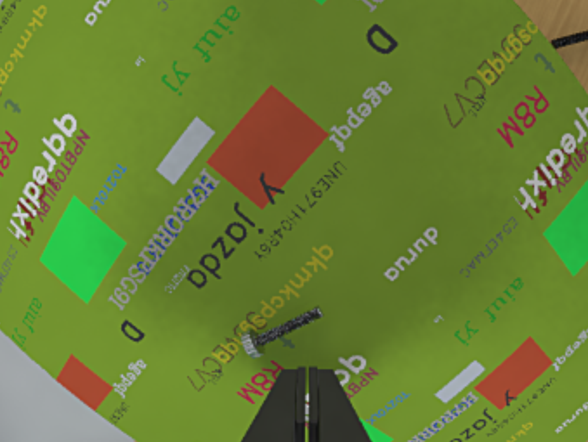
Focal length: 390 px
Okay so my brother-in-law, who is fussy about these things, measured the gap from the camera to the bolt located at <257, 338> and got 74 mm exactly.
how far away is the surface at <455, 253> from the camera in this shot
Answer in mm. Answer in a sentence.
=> In camera coordinates, the surface at <455, 253> has a depth of 72 mm.
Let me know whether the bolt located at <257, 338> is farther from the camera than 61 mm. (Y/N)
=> Y
